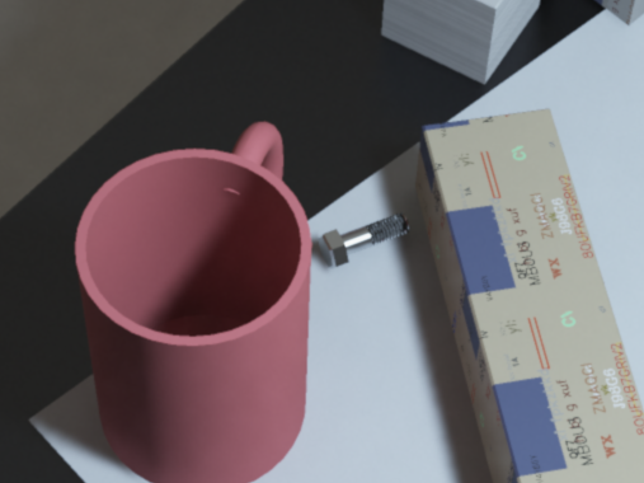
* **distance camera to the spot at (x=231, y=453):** 62.7 centimetres.
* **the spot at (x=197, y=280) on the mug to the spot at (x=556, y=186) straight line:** 12.6 centimetres.
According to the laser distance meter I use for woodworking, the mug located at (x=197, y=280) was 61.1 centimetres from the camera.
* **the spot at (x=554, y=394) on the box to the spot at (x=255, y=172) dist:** 11.1 centimetres.
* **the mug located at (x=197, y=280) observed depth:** 61.1 centimetres.
